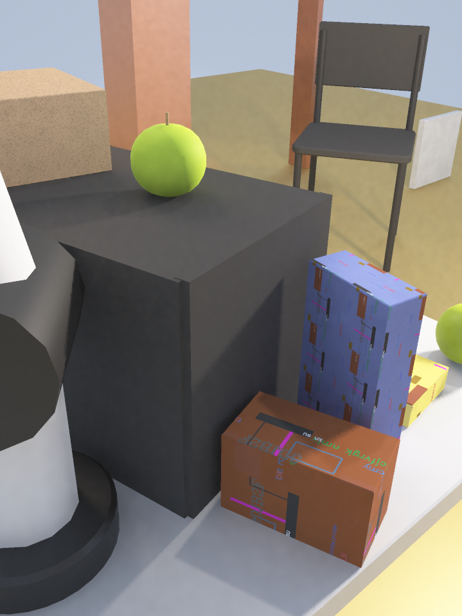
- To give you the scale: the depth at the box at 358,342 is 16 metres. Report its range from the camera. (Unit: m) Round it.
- I think there's been a mix-up: it looks like 0.5 metres, not 16 metres.
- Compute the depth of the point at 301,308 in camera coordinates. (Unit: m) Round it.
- 0.56 metres.
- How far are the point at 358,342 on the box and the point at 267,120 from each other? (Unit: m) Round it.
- 4.4 metres.
